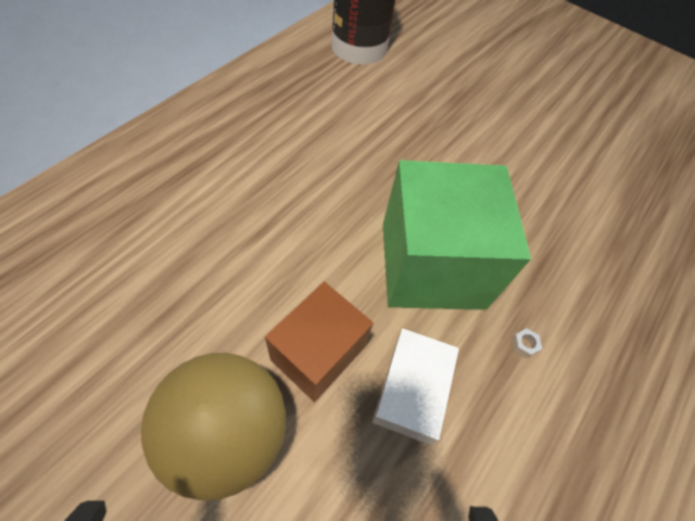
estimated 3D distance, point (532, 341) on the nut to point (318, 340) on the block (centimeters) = 12
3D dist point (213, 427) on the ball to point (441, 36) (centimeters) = 37
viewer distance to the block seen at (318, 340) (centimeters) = 19
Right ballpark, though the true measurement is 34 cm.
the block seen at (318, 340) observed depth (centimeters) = 34
